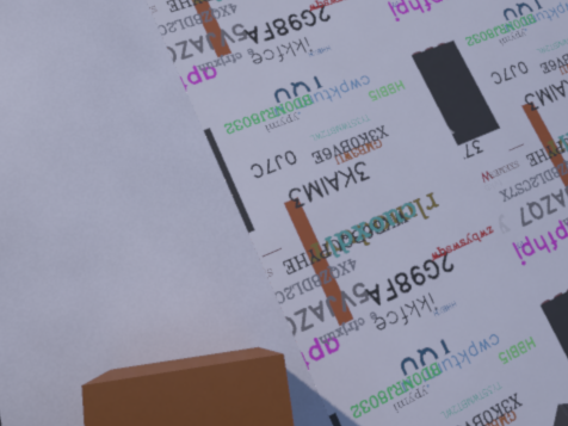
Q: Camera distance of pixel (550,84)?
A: Maybe 17.7cm.
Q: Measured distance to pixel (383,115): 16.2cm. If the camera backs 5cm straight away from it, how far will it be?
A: It works out to 21.2cm.
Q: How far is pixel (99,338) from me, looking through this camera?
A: The depth is 13.3cm.
